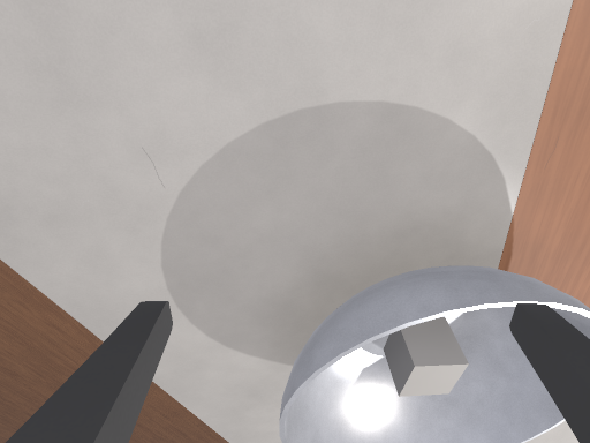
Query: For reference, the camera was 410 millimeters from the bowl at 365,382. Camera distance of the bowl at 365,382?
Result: 410 millimeters
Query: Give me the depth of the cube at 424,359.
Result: 334 millimeters
